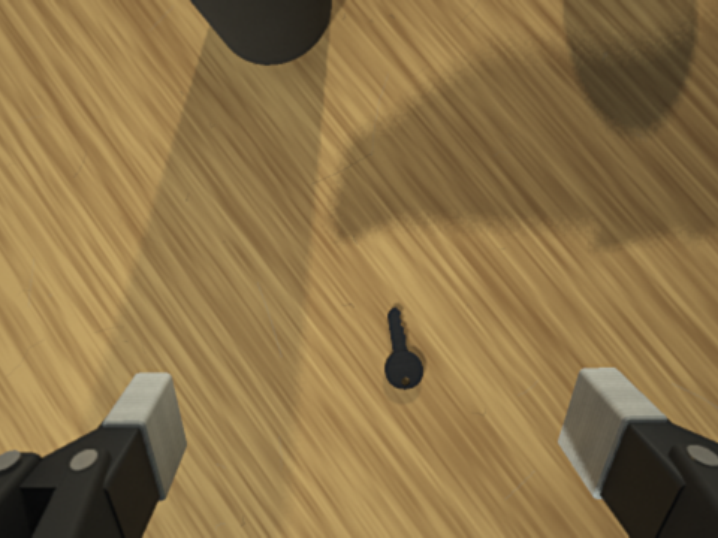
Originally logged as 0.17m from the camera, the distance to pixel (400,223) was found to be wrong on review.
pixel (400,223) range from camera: 0.197m
